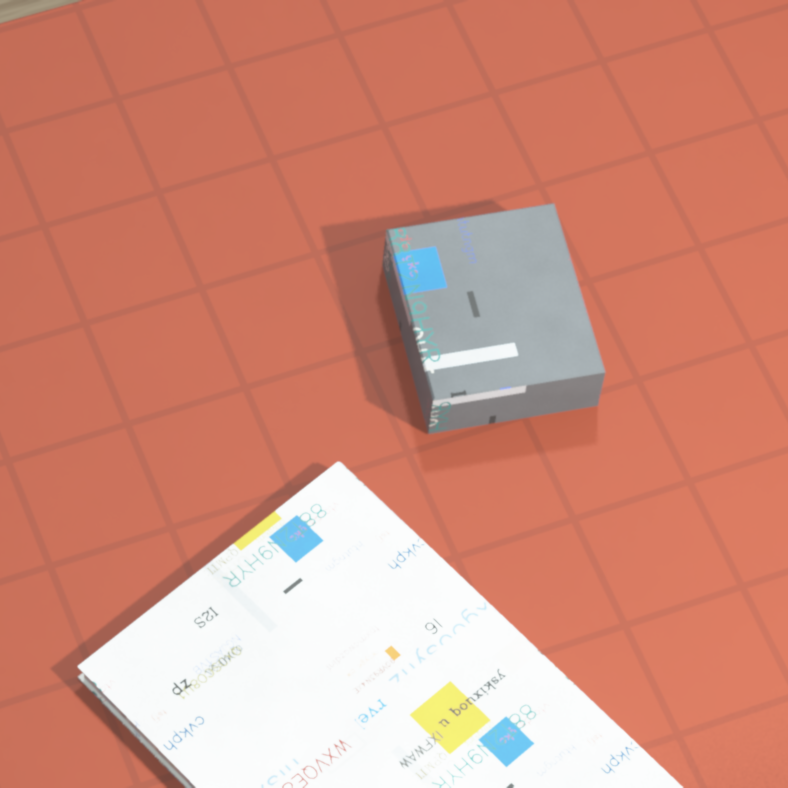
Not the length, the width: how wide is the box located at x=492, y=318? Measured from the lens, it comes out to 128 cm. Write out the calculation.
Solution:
Depth ≈ 128.0 cm, as given
Endpoints: (403, 342), (581, 293)
Size in pixels = √((581 − 403)² + (342 − 293)²) = 185 px
Focal length ≈ 3750 px
True size = depth × size in pixels / focal length = 128.0 × 185 / 3750 = 6.3 cm
